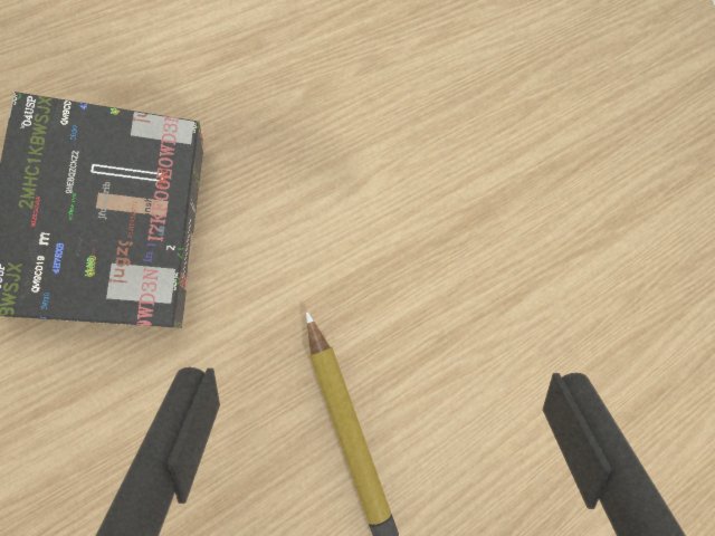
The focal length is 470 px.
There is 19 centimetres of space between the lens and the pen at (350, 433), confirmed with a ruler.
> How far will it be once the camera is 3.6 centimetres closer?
15.4 centimetres
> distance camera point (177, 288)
16.9 centimetres
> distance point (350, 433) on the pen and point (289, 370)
3.6 centimetres
